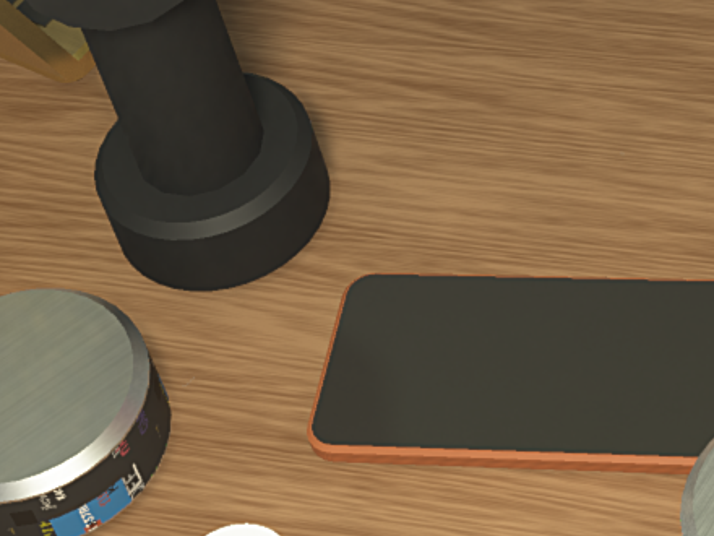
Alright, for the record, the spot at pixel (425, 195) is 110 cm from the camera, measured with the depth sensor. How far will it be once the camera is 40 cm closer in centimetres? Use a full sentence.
That comes to 70 cm.
